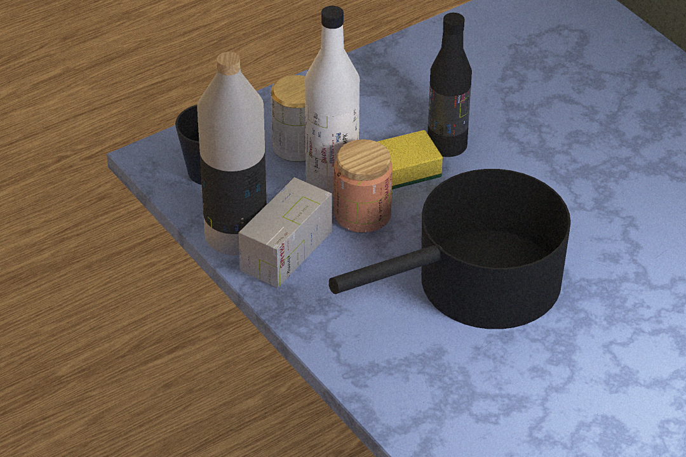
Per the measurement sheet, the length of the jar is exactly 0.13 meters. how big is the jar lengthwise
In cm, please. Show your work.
True size ≈ 13.0 cm, as given
No estimate is needed, so the answer is 13.0 cm.
